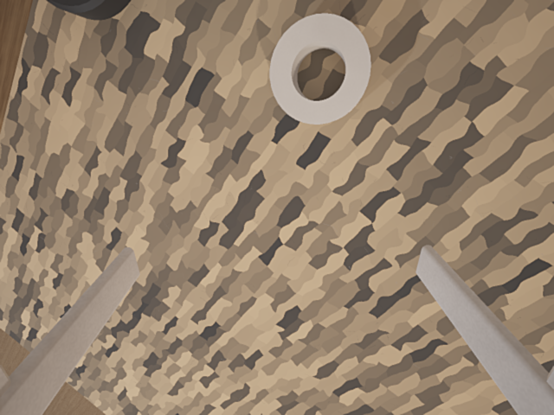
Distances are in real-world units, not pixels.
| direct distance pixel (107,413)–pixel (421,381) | 395 millimeters |
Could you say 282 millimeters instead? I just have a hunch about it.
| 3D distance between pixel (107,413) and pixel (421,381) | 395 millimeters |
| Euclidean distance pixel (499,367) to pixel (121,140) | 266 millimeters |
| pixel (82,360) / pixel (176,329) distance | 163 millimeters |
